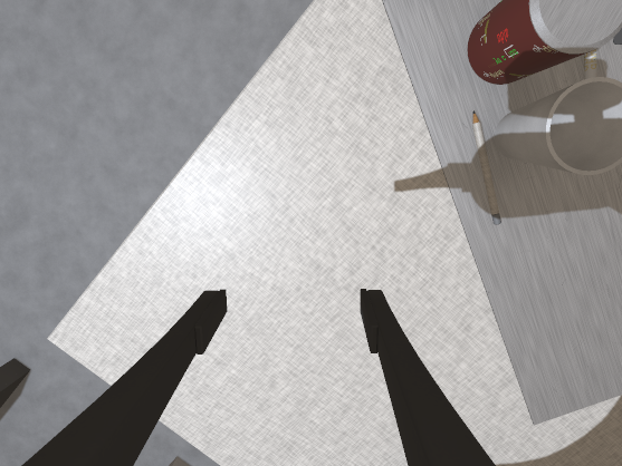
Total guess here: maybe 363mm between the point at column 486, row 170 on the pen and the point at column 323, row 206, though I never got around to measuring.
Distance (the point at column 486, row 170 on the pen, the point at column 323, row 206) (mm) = 163
